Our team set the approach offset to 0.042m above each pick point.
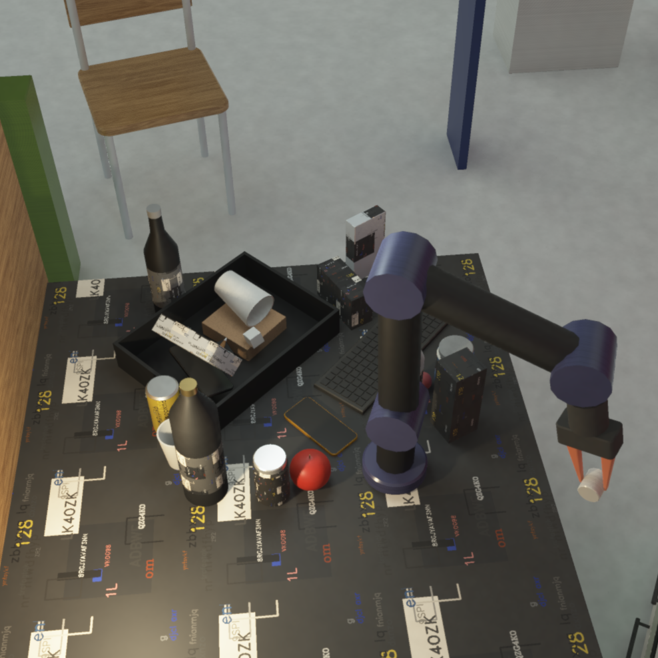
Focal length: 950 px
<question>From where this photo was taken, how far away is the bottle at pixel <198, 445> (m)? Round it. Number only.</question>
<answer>1.7</answer>
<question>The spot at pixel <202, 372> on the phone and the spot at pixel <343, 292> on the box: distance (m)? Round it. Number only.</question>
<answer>0.4</answer>
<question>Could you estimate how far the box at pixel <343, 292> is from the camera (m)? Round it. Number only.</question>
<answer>2.1</answer>
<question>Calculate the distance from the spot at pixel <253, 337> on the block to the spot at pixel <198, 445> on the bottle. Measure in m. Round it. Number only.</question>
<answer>0.4</answer>
